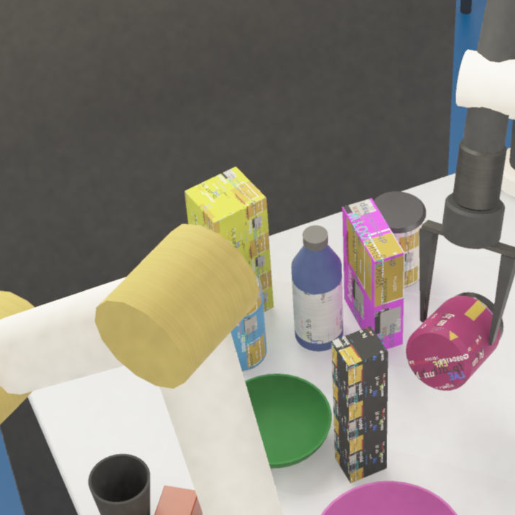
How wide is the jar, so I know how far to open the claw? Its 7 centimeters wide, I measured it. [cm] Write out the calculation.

Real size = 7.0 cm (your figure)
No estimate is needed, so the answer is 7.0 cm.
